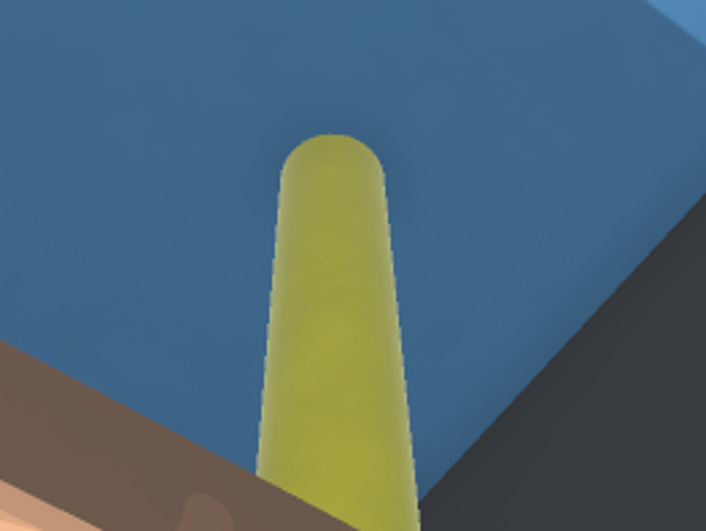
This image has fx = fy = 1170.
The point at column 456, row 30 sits 96.3 centimeters from the camera.
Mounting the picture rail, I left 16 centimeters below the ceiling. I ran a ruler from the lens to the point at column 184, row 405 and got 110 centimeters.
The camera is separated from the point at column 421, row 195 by 100.3 centimeters.
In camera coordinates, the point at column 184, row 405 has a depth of 110 centimeters.
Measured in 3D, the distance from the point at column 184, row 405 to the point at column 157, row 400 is 2.6 centimeters.
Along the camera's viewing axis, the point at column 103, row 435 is 13.9 centimeters out.
